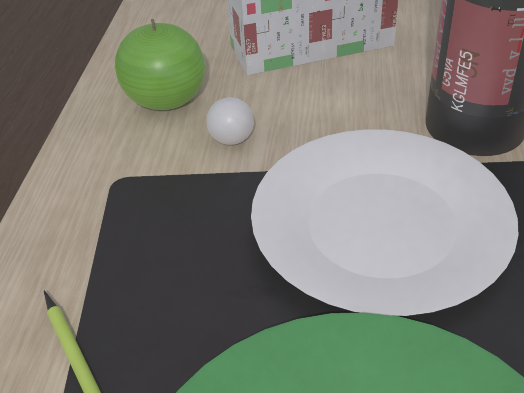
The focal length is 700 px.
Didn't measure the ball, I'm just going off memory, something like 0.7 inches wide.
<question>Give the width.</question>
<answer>1.5 inches</answer>
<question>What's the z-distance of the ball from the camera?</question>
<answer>22.5 inches</answer>
